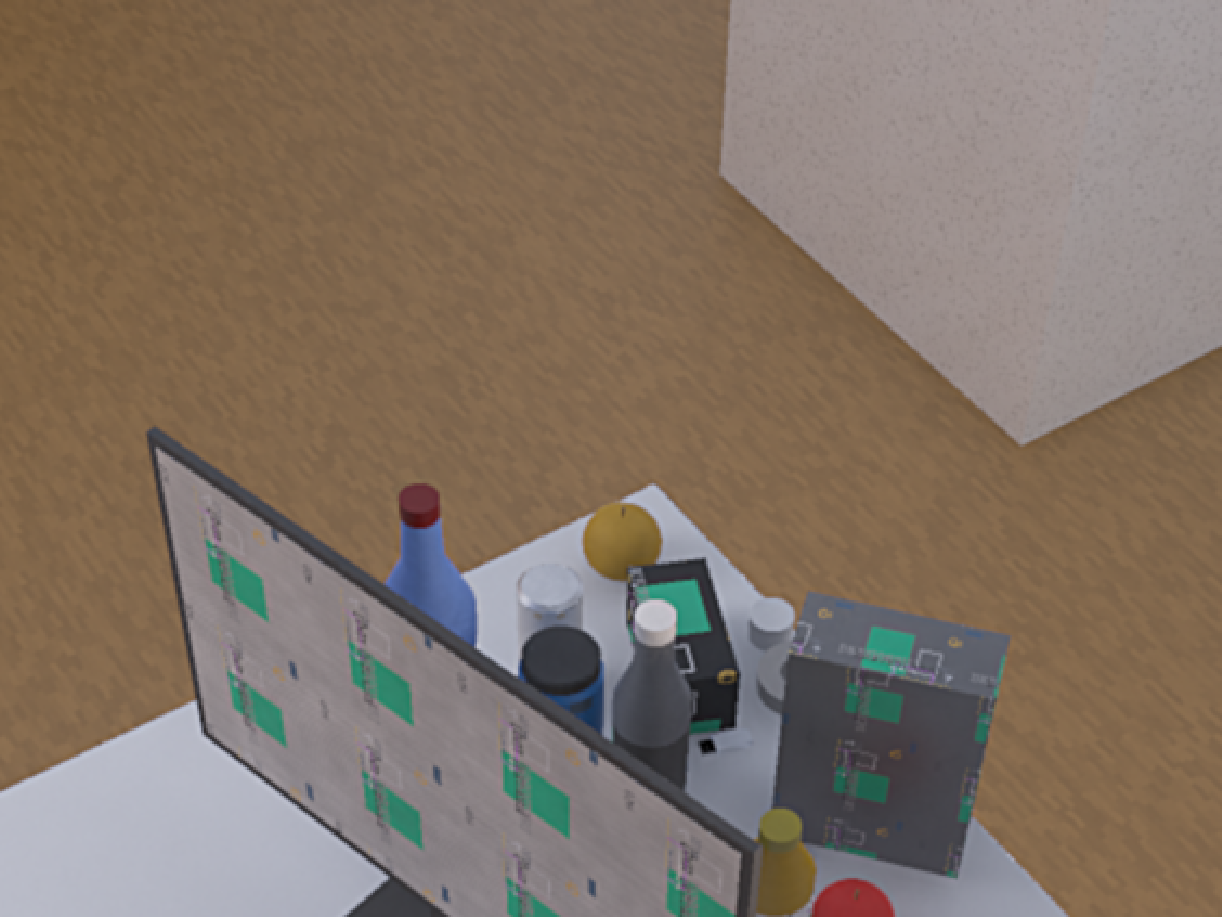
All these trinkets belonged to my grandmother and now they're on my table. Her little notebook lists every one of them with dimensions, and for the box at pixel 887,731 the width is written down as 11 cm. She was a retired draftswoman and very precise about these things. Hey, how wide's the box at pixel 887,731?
11 cm
